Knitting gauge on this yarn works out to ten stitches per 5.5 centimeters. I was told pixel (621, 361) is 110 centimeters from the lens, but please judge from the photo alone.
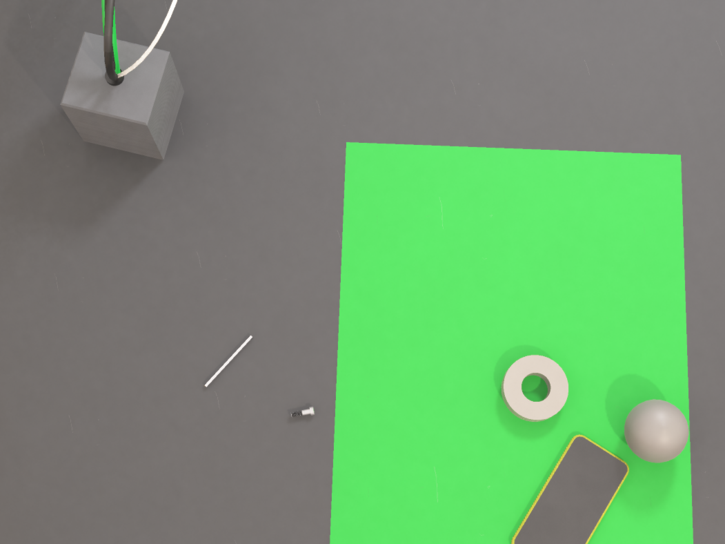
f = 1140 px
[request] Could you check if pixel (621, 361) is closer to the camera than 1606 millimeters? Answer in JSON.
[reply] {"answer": true}
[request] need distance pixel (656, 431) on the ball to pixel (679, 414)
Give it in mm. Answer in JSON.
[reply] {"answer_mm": 36}
